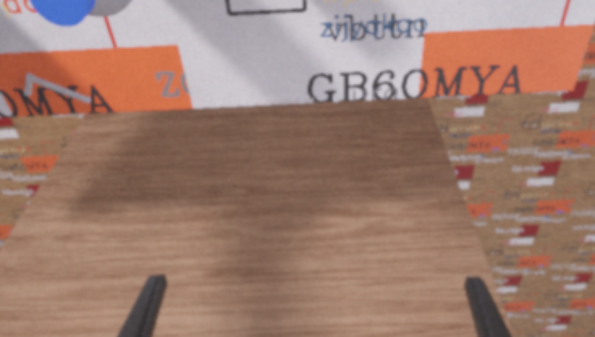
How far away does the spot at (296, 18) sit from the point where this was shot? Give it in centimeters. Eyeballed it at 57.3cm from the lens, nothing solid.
44.1
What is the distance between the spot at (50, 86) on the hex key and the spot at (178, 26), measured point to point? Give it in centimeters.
13.6
